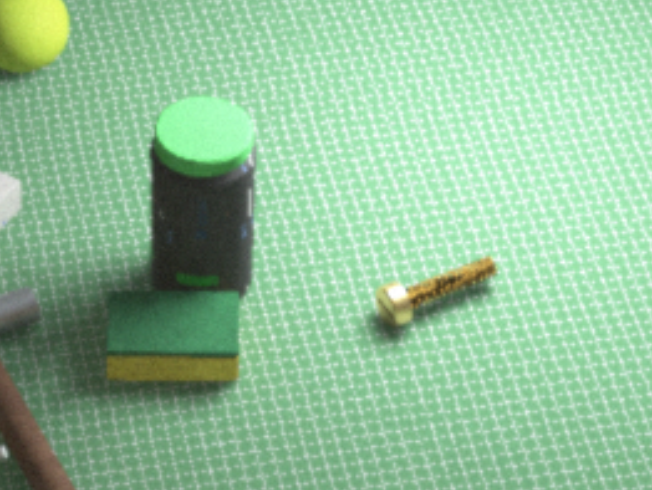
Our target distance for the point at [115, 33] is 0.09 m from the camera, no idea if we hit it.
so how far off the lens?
Roughly 2.08 m
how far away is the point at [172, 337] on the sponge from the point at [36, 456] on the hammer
Roughly 0.14 m
